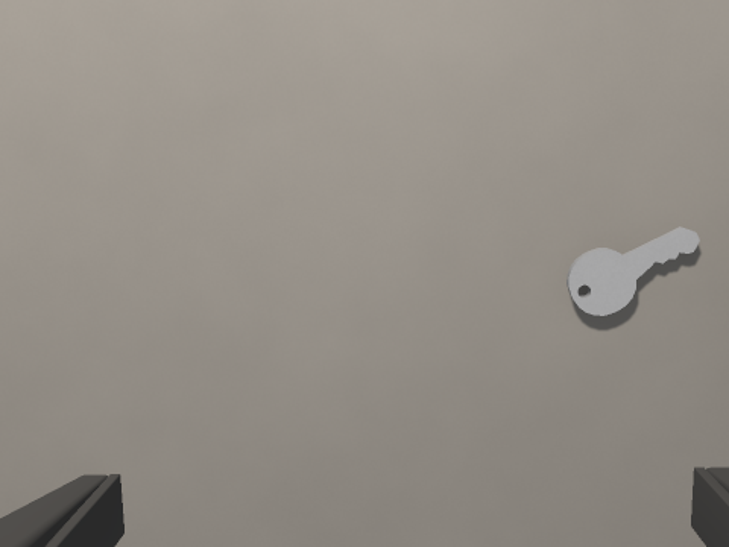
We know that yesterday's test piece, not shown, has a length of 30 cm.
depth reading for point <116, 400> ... 25 cm
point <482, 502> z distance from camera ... 24 cm
